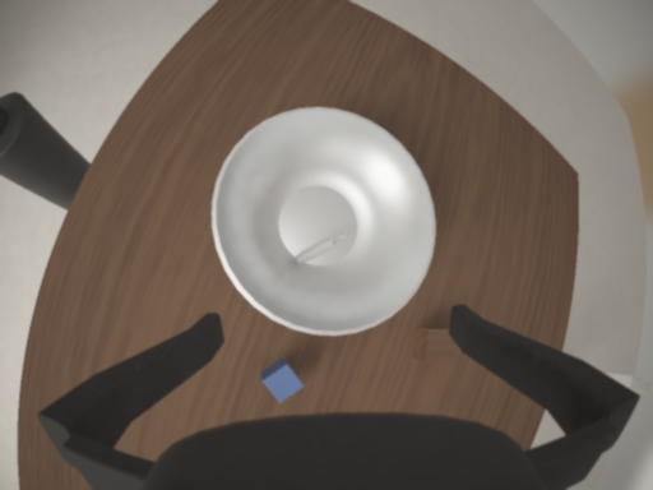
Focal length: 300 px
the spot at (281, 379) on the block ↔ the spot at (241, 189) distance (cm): 15.7
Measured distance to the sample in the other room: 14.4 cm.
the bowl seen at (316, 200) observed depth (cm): 27.5
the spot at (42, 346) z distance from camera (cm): 18.3
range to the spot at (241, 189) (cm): 23.7
